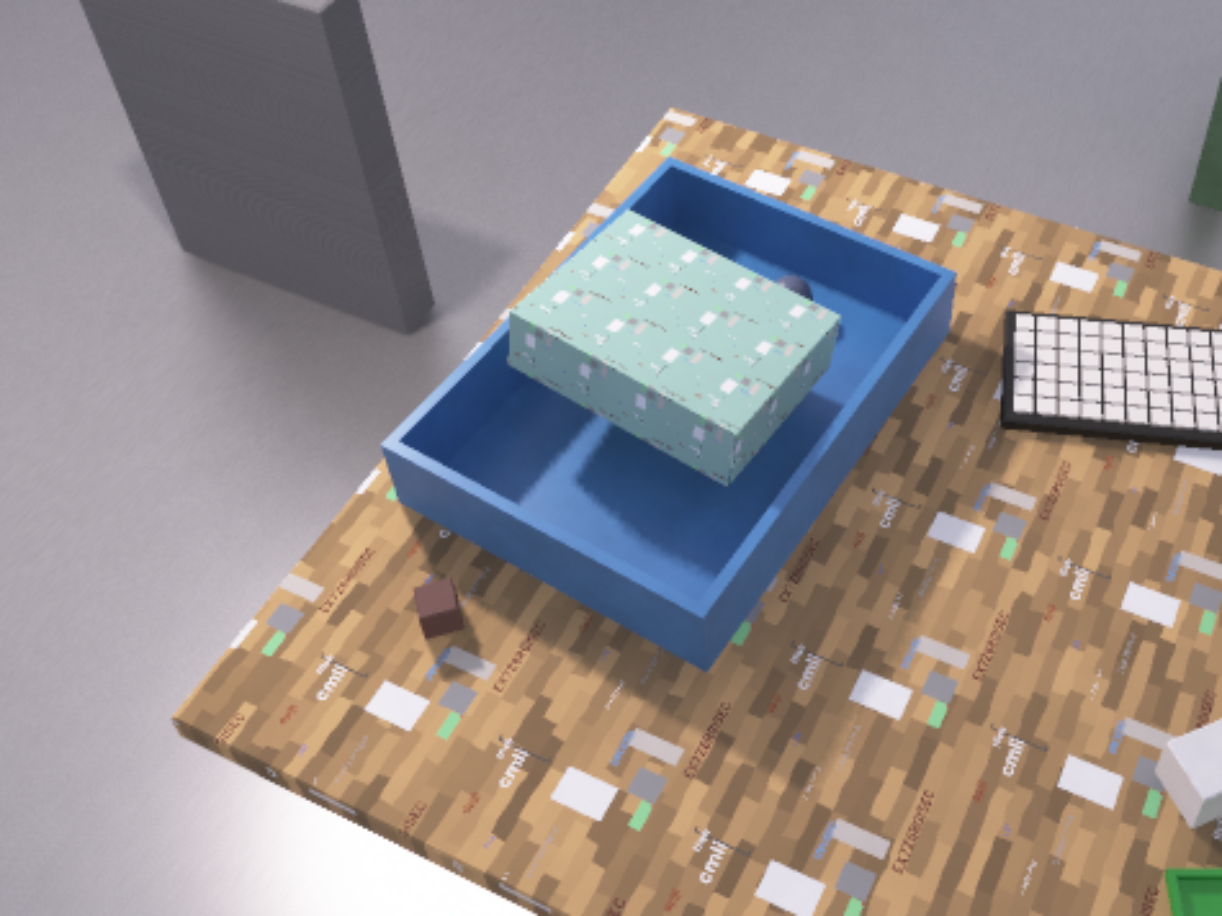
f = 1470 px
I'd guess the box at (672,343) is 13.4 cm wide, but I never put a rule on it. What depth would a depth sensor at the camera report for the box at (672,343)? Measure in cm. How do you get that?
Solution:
Real span ≈ 22.4 cm
Opposite edges: (554, 273), (794, 408)
Span in pixels = √((794 - 554)² + (408 - 273)²) = 275 px
Distance from the camera = focal length · real span / span in pixels = 1470 · 22.4 / 275 = 119.7 cm
